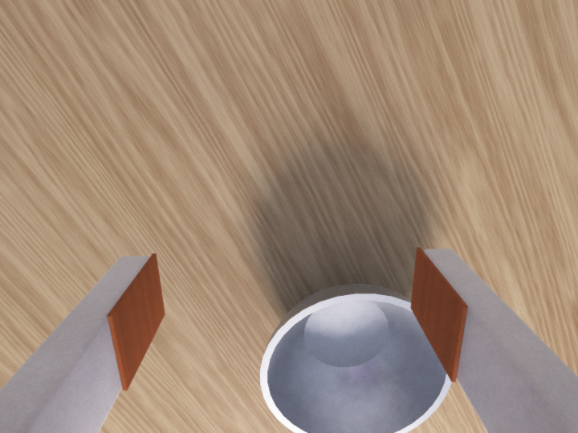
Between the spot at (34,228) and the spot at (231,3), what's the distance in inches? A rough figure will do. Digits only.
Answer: 5
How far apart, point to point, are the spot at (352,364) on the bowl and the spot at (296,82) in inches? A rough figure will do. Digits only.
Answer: 5
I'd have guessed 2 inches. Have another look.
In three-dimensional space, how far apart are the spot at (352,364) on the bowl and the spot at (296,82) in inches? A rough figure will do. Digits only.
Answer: 5
